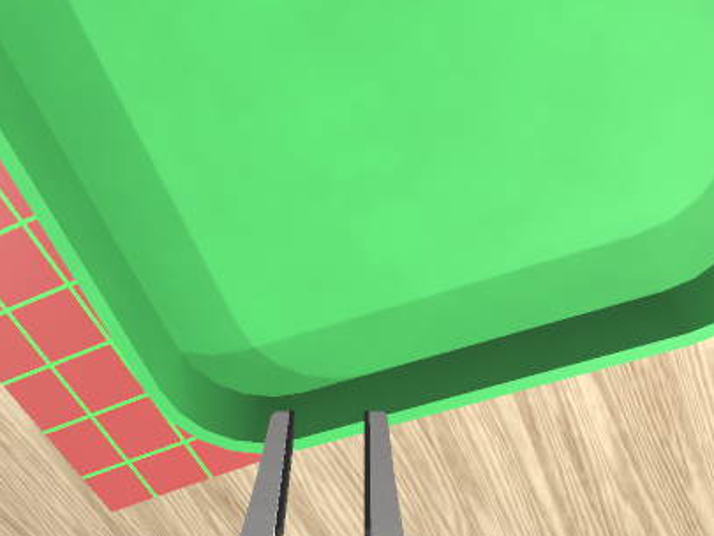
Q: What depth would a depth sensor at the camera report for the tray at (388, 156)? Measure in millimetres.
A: 328 mm
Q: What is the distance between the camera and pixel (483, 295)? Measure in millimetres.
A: 361 mm
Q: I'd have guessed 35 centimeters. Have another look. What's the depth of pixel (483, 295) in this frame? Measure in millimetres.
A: 361 mm
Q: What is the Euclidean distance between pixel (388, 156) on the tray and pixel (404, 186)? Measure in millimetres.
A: 15 mm
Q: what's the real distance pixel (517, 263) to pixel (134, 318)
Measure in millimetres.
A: 172 mm
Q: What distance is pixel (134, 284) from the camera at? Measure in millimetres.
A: 354 mm
